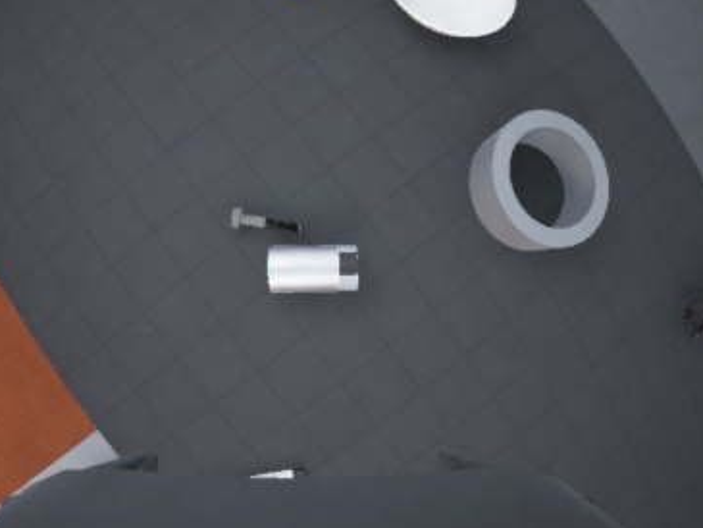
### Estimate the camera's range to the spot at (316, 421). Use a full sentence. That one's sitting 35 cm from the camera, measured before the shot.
The spot at (316, 421) sits 35 cm from the camera.

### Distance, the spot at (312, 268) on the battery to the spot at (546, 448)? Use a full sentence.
Measured point to point, the spot at (312, 268) on the battery and the spot at (546, 448) are 25.7 cm apart.

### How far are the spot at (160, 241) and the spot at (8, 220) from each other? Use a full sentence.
Measured in 3D, the distance from the spot at (160, 241) to the spot at (8, 220) is 14.6 cm.

